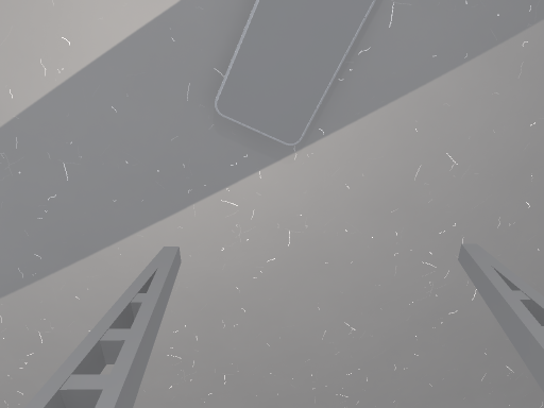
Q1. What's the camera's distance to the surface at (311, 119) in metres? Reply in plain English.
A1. 0.325 m or so.

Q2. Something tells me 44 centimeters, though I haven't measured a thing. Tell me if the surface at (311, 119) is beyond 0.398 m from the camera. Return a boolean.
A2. false

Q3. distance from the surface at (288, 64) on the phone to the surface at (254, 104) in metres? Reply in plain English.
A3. 0.039 m or so.

